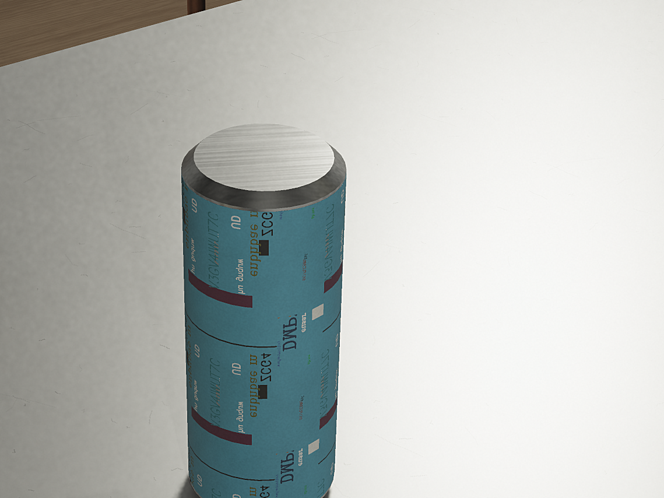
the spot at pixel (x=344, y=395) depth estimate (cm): 61.5
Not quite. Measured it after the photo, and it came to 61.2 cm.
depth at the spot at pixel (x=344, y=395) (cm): 61.2
